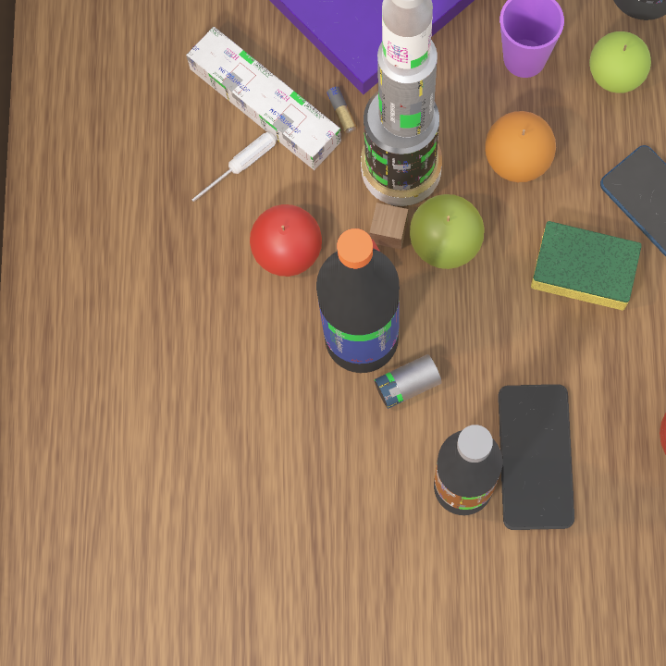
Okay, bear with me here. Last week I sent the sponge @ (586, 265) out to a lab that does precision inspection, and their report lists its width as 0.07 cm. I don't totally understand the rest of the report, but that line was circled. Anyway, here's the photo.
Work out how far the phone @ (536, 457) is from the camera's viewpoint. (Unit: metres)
About 1.55 m
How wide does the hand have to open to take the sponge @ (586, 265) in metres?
About 0.07 m, going by the photo. Is 0.07 cm a typo?
